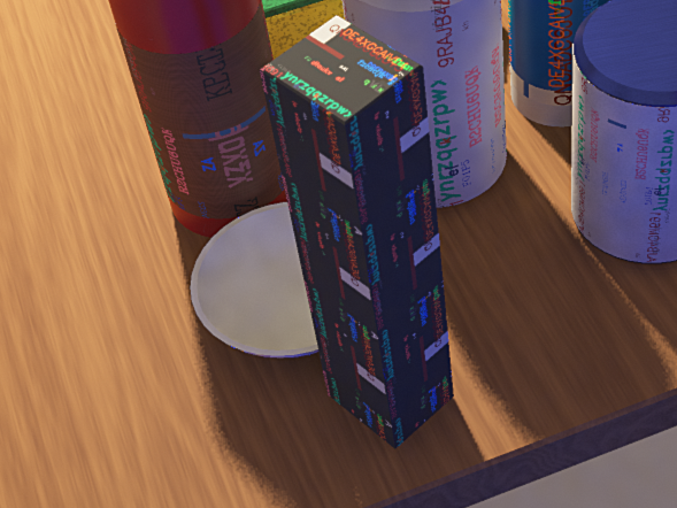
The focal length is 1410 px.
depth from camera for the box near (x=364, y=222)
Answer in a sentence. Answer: Seen from the camera, the box near (x=364, y=222) lies at a depth of 50.2 centimetres.
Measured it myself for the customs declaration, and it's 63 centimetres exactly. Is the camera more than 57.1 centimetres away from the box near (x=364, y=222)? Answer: yes
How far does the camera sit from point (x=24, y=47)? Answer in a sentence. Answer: The scene depth at point (x=24, y=47) is 103 centimetres.
